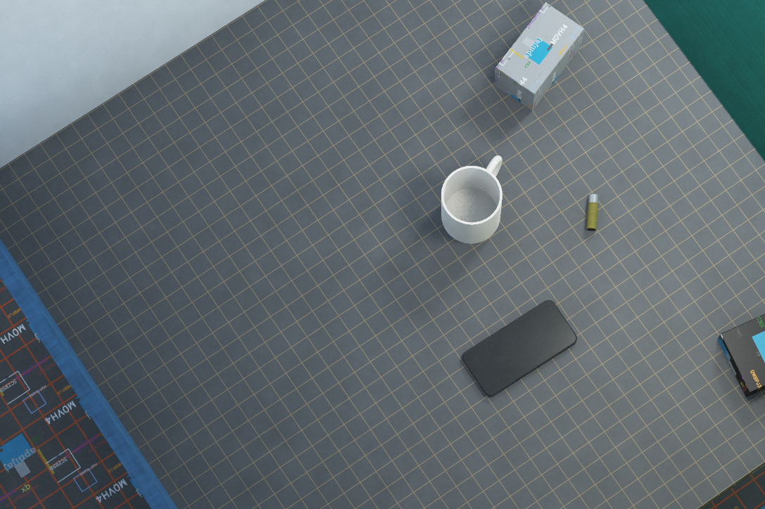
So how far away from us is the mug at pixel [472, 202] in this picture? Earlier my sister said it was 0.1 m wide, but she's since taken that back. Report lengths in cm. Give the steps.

Actual span ≈ 8.4 cm
Opposite edges: (441, 199), (501, 199)
Apparent span = 501 − 441 = 60 px
Focal length ≈ 2080 px
Depth = focal length × actual span ÷ apparent span = 2080 × 8.4 ÷ 60 = 291.2 cm
